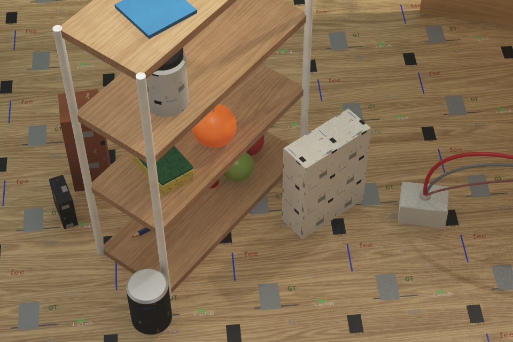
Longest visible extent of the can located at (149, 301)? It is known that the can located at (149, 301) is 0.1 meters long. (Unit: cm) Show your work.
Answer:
True size = 10.0 cm, as given
There's nothing to calculate: the length is 10.0 cm.
